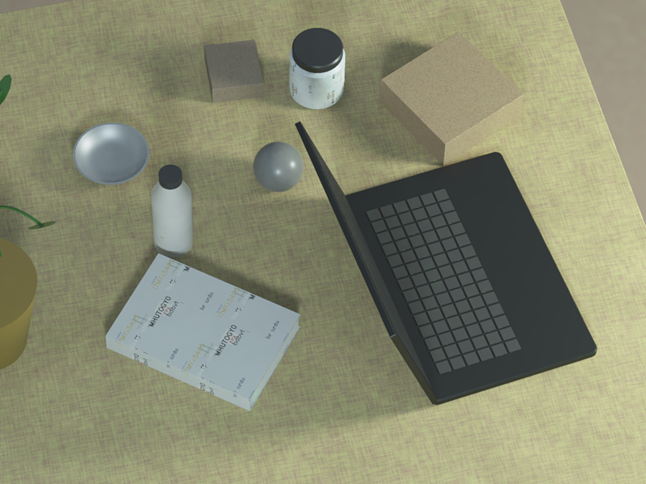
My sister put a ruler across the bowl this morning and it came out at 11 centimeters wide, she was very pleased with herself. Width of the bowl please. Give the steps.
Actual size = 11.0 cm (given)
Answer: 11.0 cm
